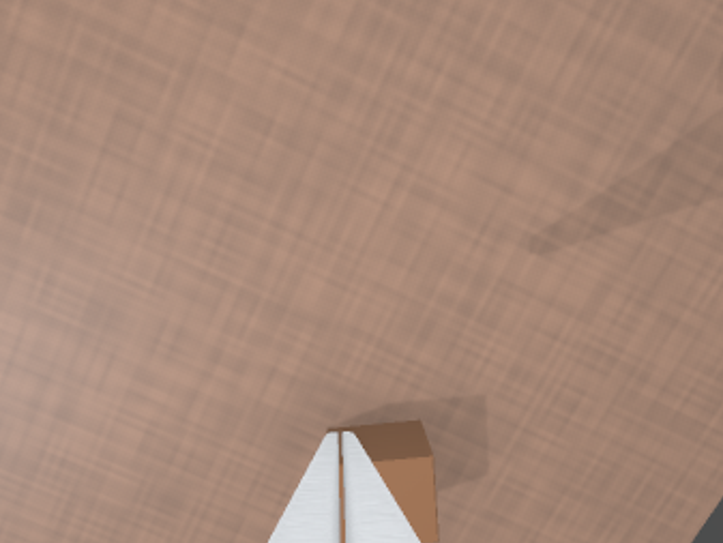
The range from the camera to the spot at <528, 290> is 7.6 inches.
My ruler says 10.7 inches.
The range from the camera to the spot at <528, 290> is 10.7 inches.
